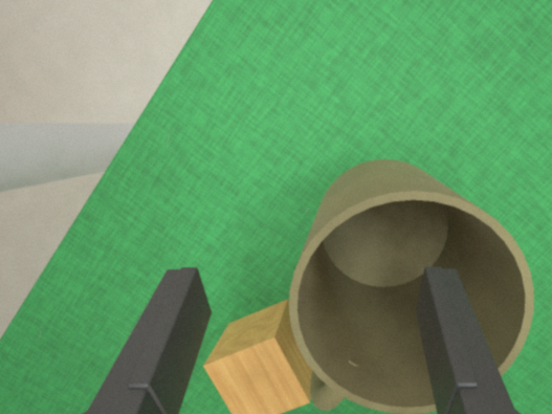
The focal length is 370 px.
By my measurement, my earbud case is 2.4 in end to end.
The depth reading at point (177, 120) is 10 in.
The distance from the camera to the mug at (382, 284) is 9 in.
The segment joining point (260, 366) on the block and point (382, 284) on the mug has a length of 4 in.
